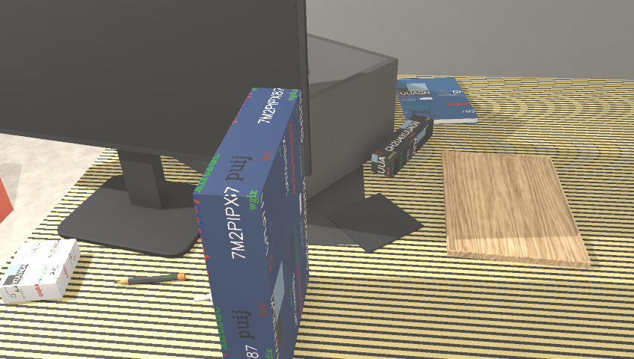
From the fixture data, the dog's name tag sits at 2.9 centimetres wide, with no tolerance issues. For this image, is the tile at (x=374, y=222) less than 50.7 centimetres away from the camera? nope
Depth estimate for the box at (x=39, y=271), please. approx. 69.6 centimetres
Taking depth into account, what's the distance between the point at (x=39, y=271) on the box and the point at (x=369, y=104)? approx. 55.1 centimetres
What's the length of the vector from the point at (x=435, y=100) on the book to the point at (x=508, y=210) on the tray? approx. 38.2 centimetres
